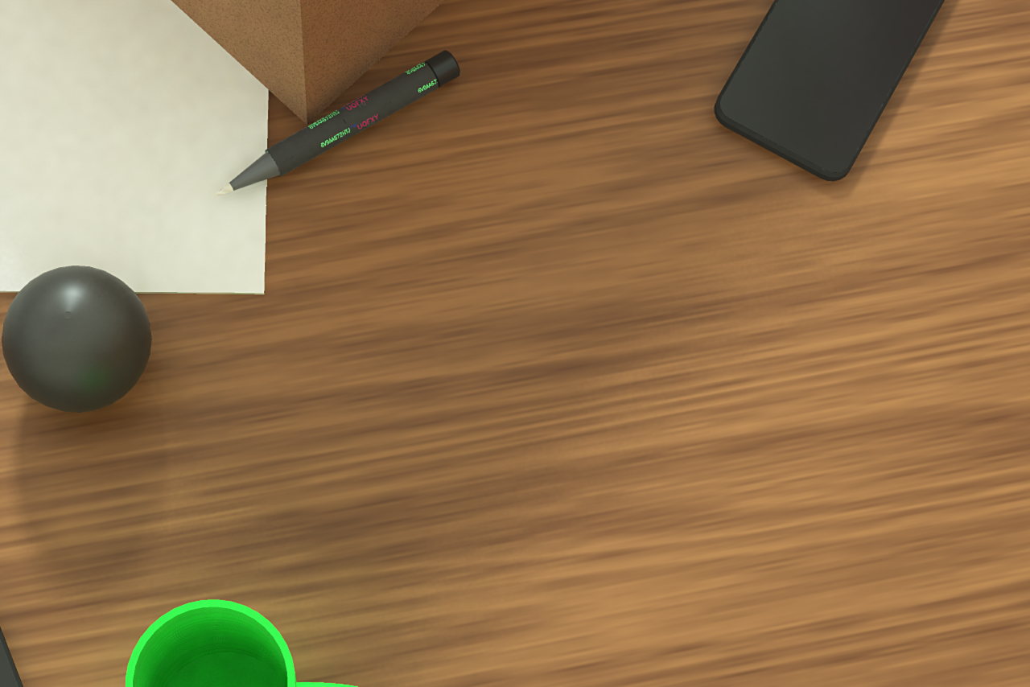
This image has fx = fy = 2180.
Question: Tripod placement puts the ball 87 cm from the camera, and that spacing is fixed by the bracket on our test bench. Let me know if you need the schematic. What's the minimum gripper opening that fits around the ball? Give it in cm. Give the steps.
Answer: Distance from the camera = 87.0 cm (as stated)
Edge pixels: (24, 286), (128, 390)
Apparent size = sqrt((128 - 24)^2 + (390 - 286)^2) = 147 px
Real size = distance from the camera * apparent size / focal length = 87.0 * 147 / 2180 = 5.9 cm
